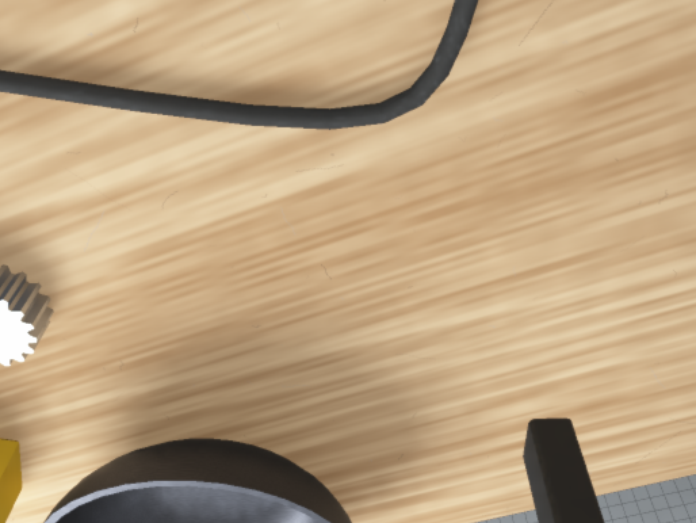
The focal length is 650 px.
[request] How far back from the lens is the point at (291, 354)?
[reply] 0.24 metres
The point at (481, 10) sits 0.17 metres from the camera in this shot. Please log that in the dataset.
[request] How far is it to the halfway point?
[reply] 0.085 metres
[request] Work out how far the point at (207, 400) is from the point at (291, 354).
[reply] 0.044 metres
